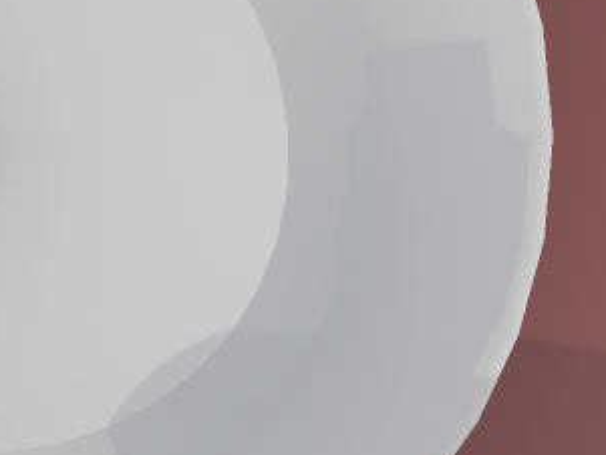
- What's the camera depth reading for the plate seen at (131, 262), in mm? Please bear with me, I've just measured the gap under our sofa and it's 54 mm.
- Around 237 mm
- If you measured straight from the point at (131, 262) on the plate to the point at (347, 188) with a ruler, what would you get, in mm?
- Around 48 mm
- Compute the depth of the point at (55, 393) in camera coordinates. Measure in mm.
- Around 246 mm
